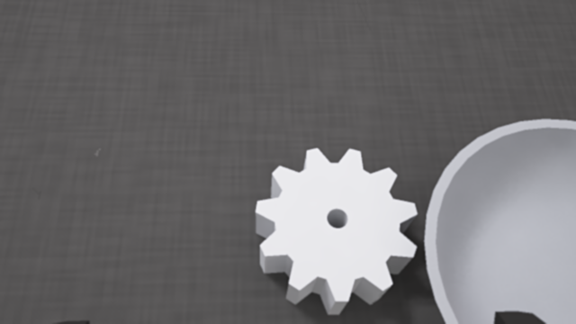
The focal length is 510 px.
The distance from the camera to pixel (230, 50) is 7.8 inches.
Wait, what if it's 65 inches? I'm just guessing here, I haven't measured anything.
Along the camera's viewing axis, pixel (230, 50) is 7.8 inches out.
